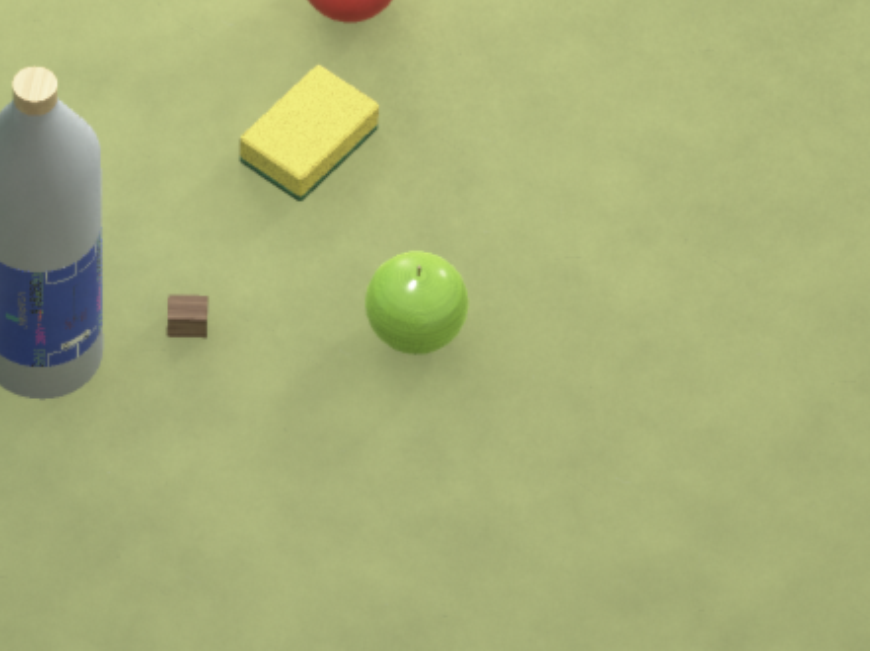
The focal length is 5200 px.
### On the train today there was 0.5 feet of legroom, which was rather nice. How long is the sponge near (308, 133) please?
About 0.3 feet.

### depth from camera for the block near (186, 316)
About 12.3 feet.

